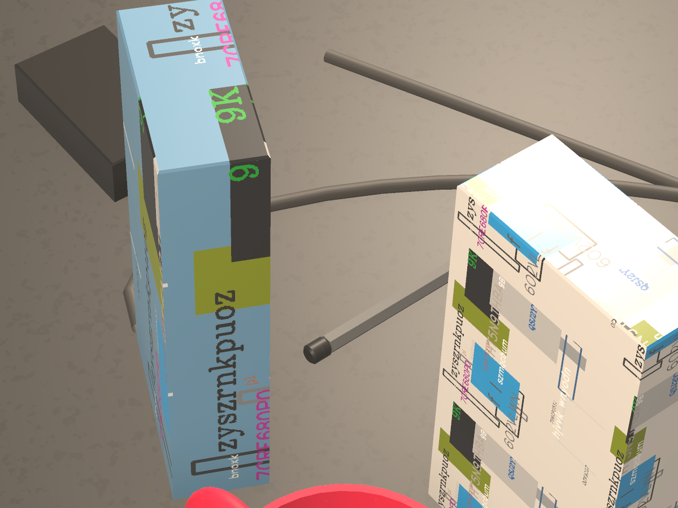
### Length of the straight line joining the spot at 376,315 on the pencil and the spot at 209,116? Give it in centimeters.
The distance from the spot at 376,315 on the pencil to the spot at 209,116 is 18.7 cm.

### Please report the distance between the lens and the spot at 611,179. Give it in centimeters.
Measured from the camera, the spot at 611,179 is 92.7 cm away.

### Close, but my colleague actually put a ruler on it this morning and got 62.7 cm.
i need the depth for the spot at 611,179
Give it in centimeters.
The camera is separated from the spot at 611,179 by 62.7 cm.

